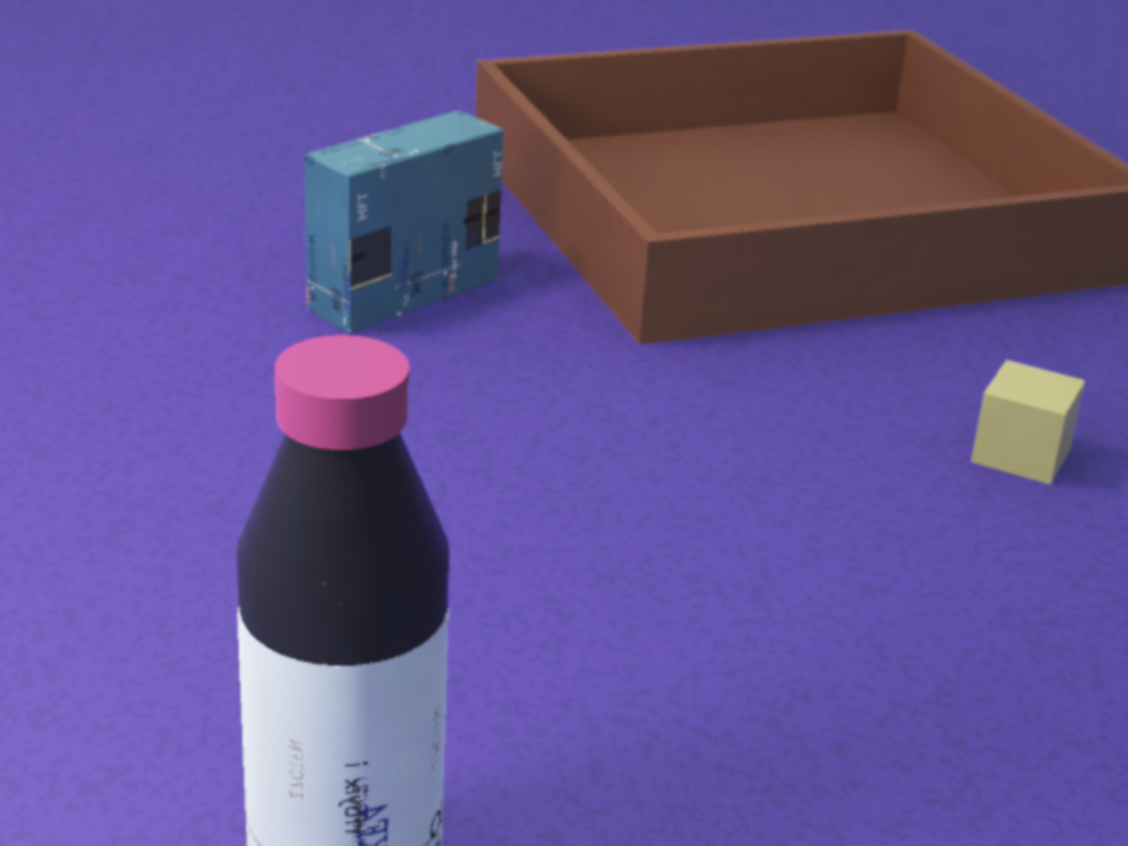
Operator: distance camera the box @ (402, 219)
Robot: 779 mm
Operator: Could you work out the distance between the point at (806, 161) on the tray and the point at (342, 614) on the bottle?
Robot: 609 mm
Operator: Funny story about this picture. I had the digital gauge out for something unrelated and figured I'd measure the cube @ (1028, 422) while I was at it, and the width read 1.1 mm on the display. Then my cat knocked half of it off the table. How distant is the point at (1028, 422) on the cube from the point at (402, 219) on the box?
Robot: 269 mm
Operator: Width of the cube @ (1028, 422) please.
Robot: 1.1 mm can't be right. It looks like about 34 mm.
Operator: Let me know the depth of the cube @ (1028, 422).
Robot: 696 mm
